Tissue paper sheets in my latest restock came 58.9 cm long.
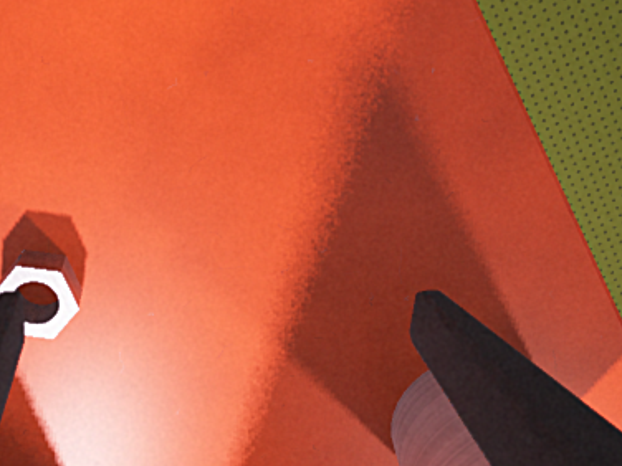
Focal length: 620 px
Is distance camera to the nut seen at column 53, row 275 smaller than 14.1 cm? no
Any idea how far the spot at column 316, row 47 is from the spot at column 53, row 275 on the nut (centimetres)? 11.3 cm
